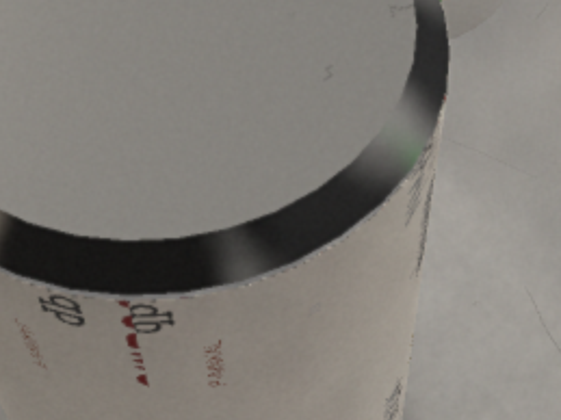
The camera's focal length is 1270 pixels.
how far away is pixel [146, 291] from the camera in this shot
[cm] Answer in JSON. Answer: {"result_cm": 12.7}
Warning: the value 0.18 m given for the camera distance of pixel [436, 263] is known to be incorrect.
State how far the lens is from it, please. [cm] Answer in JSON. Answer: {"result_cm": 26.5}
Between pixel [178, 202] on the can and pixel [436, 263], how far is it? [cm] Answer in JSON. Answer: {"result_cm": 14.4}
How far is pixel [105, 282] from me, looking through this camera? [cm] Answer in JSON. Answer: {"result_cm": 12.7}
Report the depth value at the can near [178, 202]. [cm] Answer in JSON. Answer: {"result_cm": 12.8}
